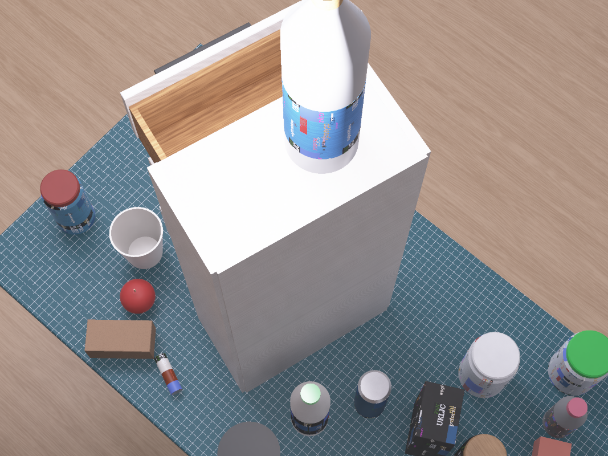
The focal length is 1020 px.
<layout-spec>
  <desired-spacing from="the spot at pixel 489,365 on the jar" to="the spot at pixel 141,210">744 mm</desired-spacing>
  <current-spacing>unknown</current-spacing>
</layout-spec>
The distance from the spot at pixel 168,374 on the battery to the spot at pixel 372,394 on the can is 358 mm.
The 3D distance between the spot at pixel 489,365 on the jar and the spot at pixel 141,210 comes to 635 mm.
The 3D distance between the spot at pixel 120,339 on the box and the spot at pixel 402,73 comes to 1281 mm.
